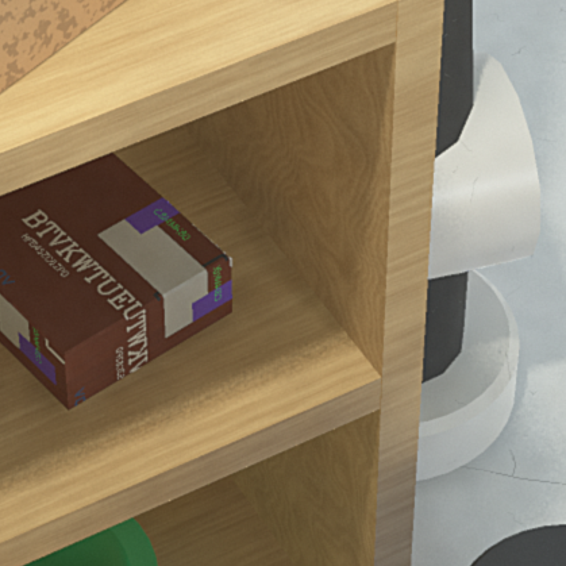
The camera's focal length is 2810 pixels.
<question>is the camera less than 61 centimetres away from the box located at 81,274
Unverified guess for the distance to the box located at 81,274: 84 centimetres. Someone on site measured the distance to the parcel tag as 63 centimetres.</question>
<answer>no</answer>
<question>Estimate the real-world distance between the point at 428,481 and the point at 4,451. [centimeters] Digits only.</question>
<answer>27</answer>
